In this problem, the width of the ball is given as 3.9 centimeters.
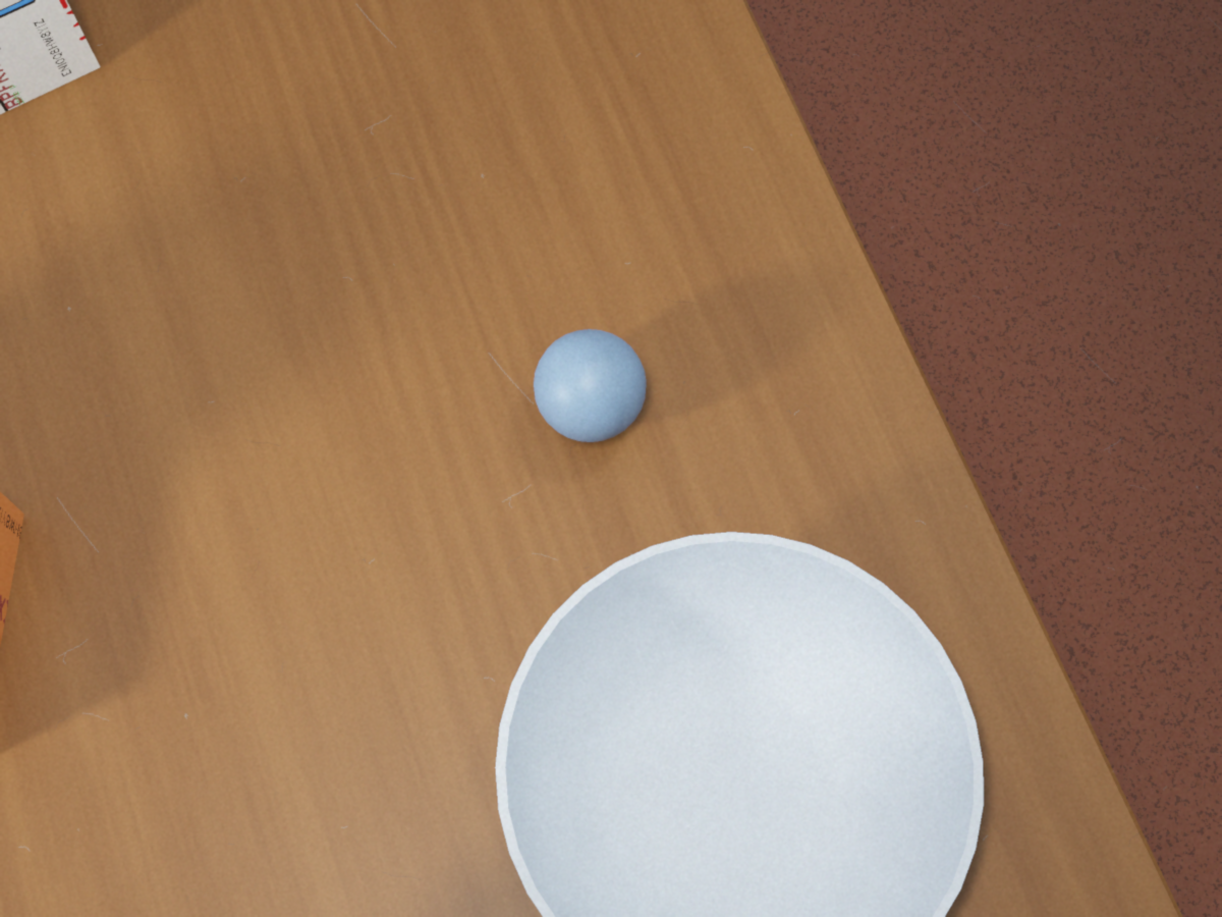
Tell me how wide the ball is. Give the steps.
True span = 3.9 cm (as stated)
Answer: 3.9 cm
